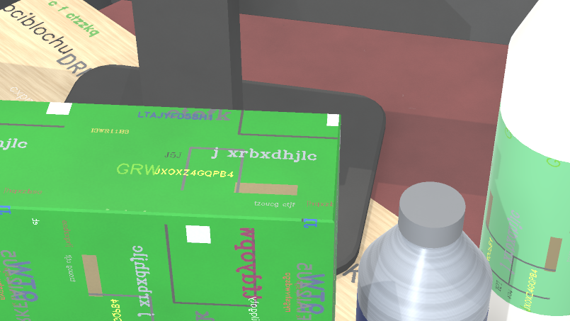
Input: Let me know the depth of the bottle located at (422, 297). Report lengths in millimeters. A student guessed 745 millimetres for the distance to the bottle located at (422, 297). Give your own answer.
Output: 535 millimetres
